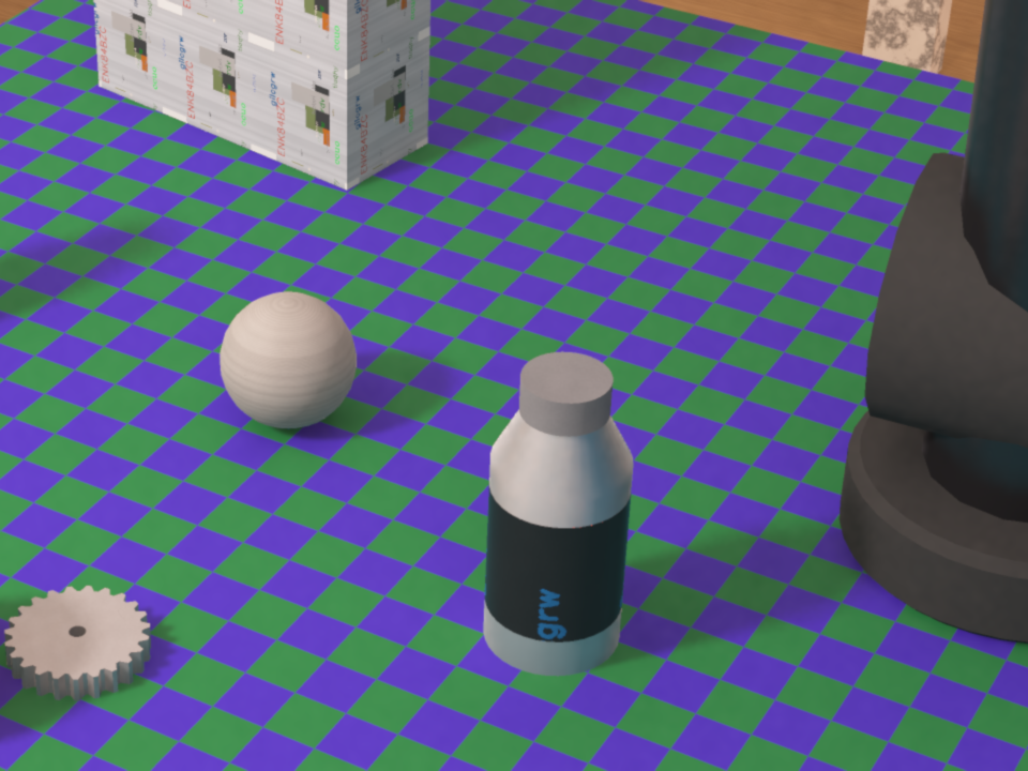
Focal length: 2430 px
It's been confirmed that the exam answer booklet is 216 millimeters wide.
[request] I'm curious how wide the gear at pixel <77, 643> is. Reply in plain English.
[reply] Maybe 49 millimeters.
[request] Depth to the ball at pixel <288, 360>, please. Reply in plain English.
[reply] The camera is 917 millimeters from the ball at pixel <288, 360>.
